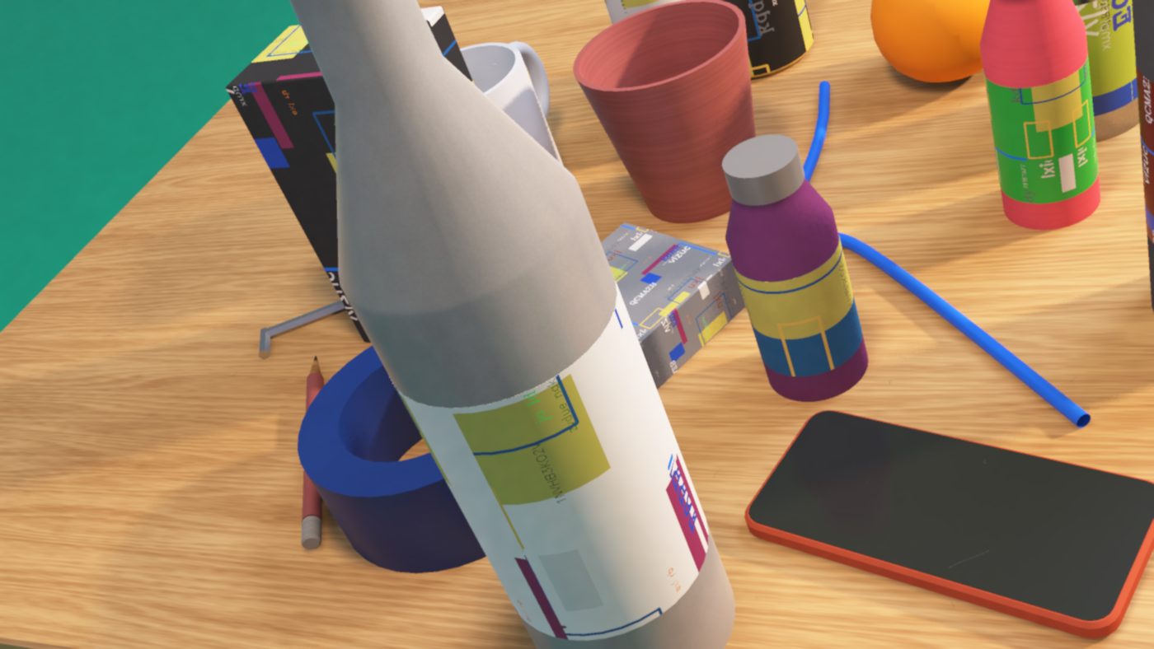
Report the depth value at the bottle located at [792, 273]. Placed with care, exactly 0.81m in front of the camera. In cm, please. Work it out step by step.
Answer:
Depth ≈ 81.0 cm, as given
No estimate is needed, so the answer is 81.0 cm.
